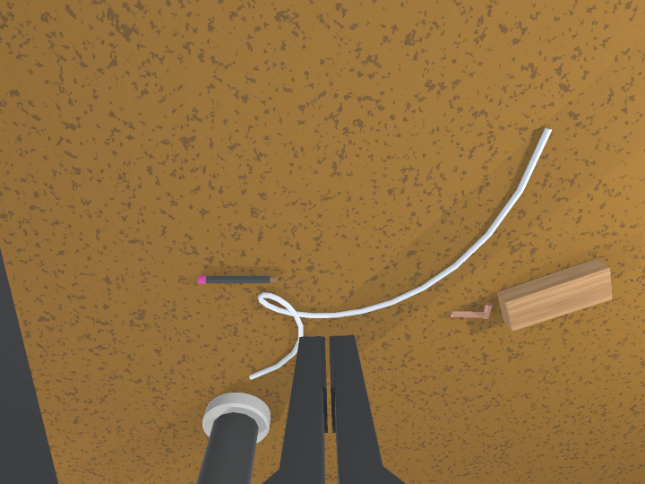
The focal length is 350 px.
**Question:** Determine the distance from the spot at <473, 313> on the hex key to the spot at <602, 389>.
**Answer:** The Euclidean distance from the spot at <473, 313> on the hex key to the spot at <602, 389> measures 25.2 centimeters.

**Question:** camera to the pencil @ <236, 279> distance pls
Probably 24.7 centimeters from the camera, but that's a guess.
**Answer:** The depth of the pencil @ <236, 279> is 38.1 centimeters.

